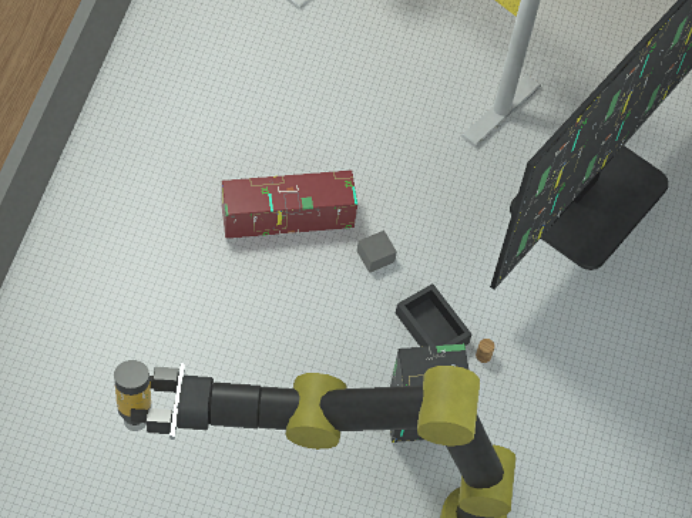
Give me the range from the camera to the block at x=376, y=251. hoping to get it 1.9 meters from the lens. 2.59 meters
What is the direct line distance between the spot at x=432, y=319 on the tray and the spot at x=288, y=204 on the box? 0.27 meters
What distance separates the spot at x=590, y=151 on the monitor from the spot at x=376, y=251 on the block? 0.35 meters
